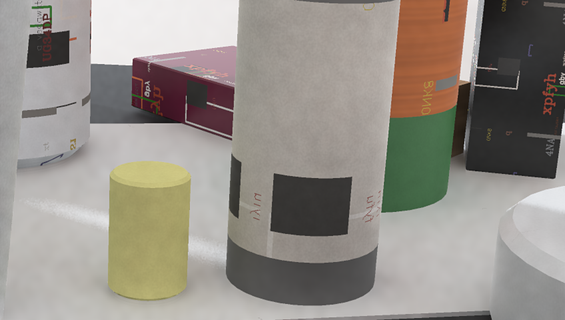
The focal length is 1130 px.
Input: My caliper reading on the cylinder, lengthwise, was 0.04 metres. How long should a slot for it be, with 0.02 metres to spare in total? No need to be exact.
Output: That would be 0.06 metres.
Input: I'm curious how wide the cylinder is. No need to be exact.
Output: The cylinder measures 0.02 metres across.
